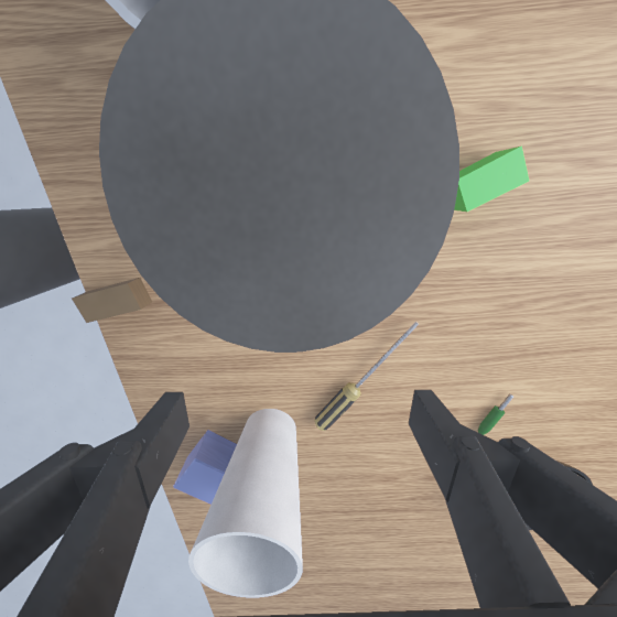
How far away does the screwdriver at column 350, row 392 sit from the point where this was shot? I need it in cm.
24.5
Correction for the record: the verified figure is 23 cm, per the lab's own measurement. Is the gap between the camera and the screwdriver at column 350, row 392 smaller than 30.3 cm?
Yes
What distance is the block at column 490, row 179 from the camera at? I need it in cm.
15.9
